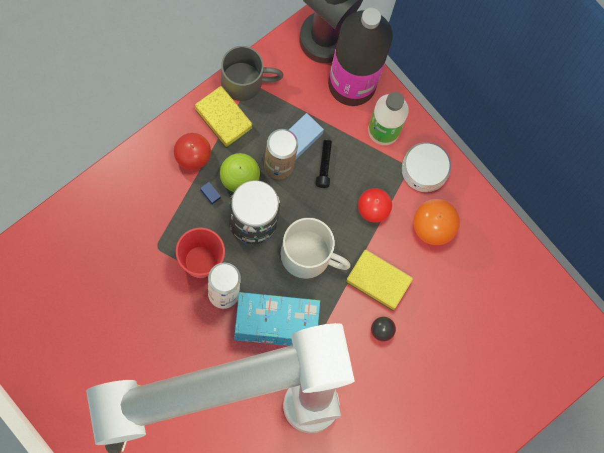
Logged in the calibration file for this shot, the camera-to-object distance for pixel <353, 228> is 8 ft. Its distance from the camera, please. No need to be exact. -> 8 ft.
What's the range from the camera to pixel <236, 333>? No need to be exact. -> 8 ft.
